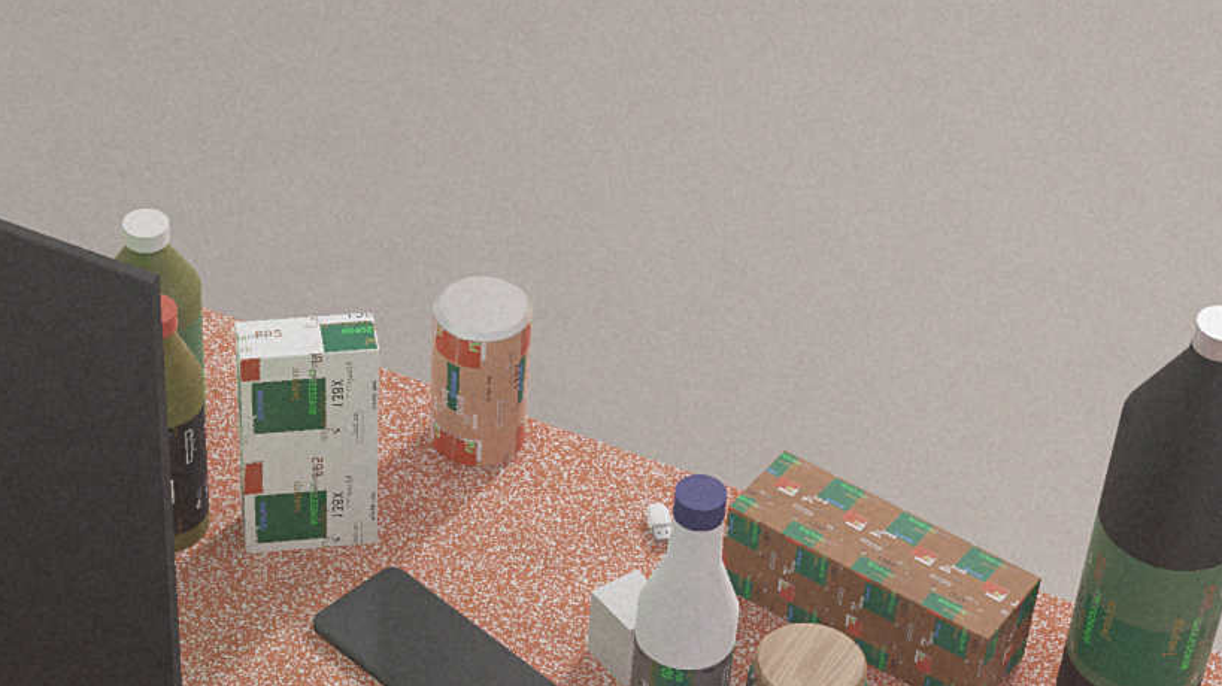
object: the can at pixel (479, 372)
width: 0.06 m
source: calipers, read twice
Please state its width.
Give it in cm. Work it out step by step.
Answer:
Real size = 6.0 cm (your figure)
So the width is 6.0 cm.
